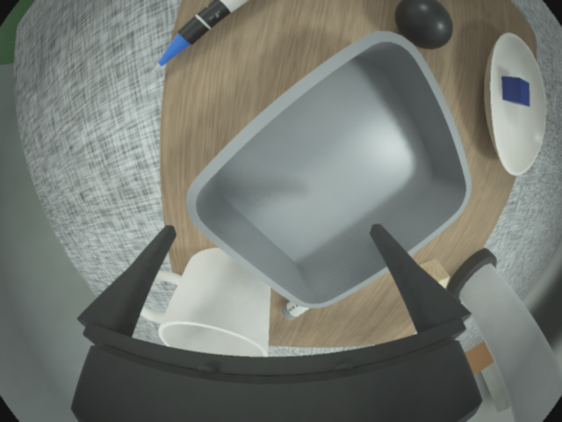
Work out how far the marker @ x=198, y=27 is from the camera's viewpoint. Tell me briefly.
8.3 centimeters, roughly.
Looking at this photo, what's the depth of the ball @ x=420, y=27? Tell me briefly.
Roughly 6.6 centimeters.
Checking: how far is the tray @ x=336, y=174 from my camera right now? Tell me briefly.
Depth: 14 centimeters.
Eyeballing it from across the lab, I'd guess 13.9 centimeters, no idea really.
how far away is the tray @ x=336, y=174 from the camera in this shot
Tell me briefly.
I'd estimate 14 centimeters.
